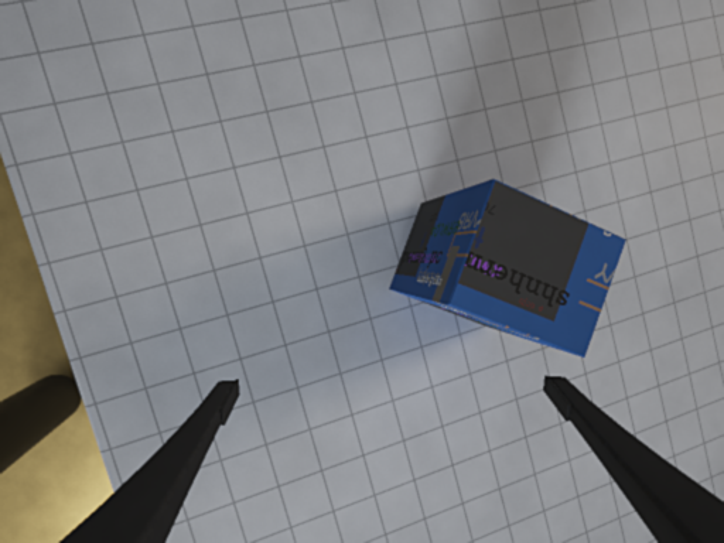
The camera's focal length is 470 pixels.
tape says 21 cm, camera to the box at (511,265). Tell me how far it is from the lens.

The depth is 21 cm.

